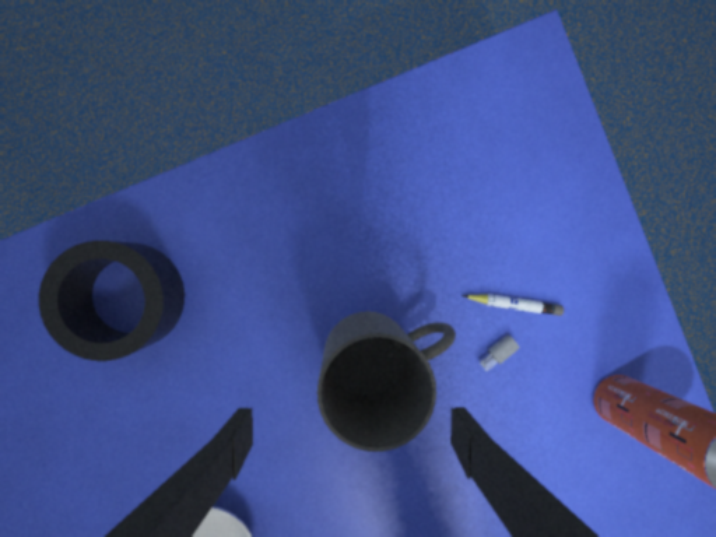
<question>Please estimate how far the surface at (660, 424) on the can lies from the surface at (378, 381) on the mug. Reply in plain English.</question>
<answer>Straight line: 24.7 cm.</answer>
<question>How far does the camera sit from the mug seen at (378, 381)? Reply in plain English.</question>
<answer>The camera is 39.7 cm from the mug seen at (378, 381).</answer>
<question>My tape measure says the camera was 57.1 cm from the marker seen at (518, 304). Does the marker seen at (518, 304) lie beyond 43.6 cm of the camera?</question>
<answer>Yes</answer>
